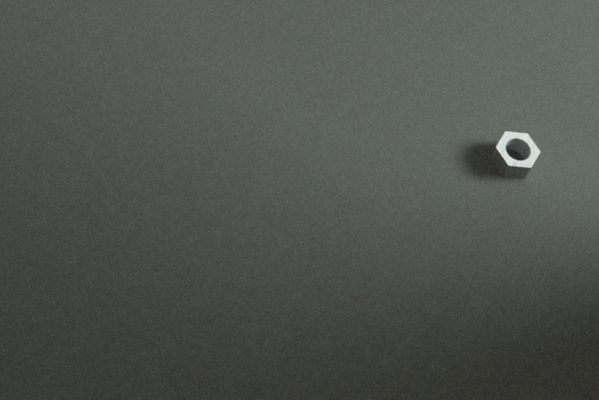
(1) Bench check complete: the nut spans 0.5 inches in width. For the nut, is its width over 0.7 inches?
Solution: No.
